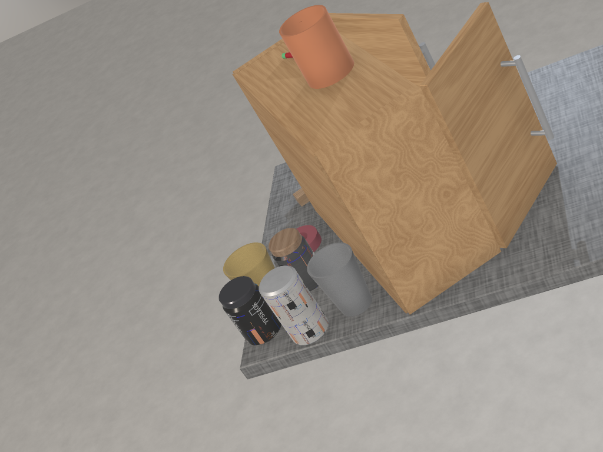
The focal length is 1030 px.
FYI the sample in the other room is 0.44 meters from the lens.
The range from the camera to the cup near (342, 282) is 1.58 meters.
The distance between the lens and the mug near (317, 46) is 1.51 meters.
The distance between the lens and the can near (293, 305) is 1.58 meters.
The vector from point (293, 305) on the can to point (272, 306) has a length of 0.03 meters.
